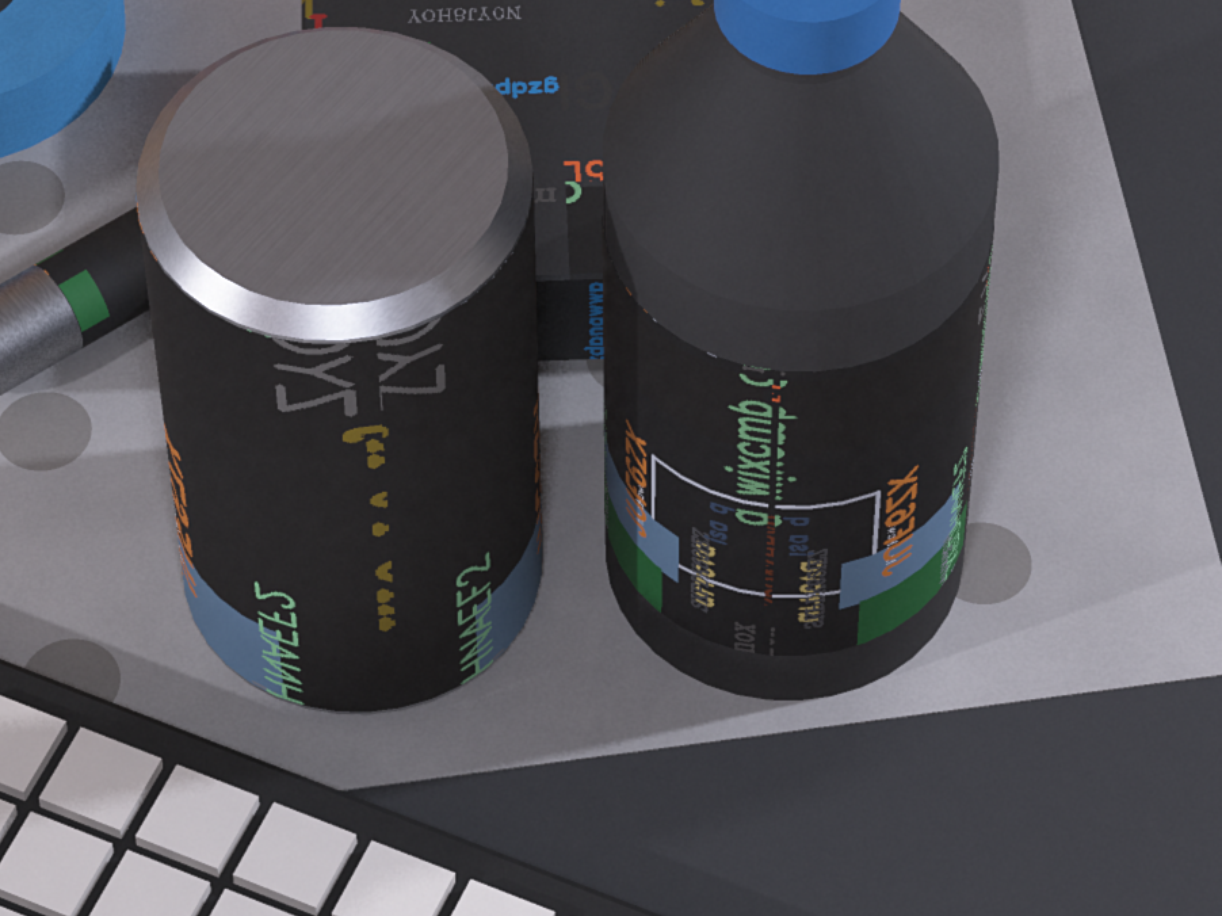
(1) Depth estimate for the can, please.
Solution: The can sits about 34.1 inches away.
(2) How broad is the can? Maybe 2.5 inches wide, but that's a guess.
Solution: My estimate is 2.6 inches.
